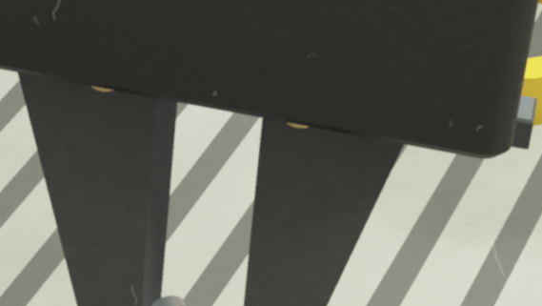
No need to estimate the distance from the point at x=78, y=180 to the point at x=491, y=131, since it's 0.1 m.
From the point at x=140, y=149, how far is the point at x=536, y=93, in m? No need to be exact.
0.51

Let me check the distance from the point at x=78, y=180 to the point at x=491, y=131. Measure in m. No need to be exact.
0.1

